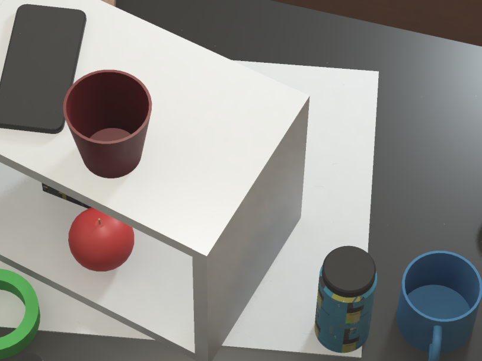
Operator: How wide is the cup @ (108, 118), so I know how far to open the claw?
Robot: 0.09 m wide.
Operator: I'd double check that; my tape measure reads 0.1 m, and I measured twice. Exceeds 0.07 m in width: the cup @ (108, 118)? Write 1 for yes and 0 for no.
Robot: 1
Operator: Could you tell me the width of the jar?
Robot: 0.07 m wide.
